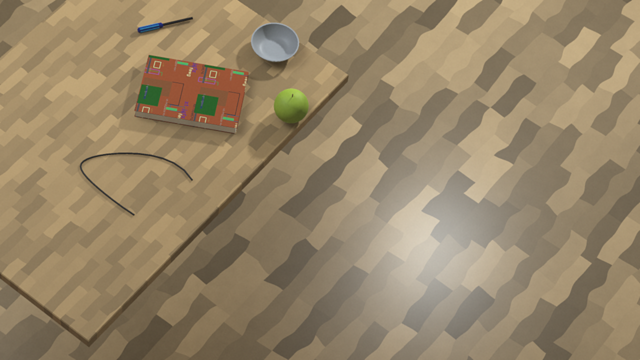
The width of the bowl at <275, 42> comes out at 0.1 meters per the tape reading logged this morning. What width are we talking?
0.1 meters.
